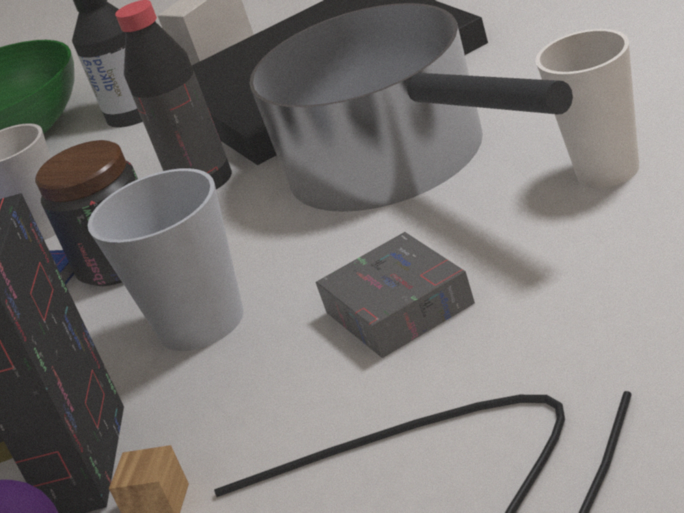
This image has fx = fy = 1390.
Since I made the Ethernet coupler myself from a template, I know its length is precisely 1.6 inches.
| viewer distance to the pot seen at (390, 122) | 40.7 inches |
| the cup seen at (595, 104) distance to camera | 37.7 inches |
